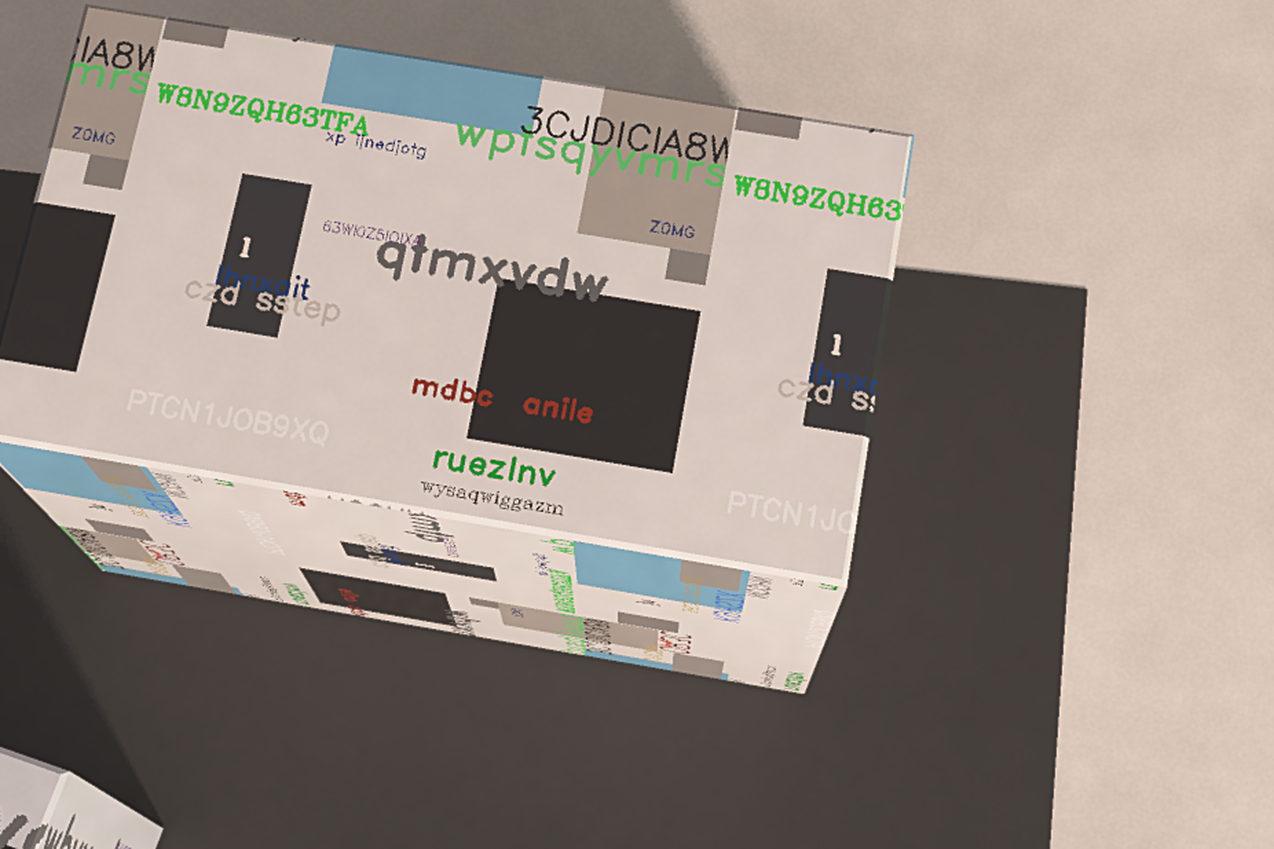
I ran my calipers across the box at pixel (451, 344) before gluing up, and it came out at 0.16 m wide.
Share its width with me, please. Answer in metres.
The answer is 0.16 m.
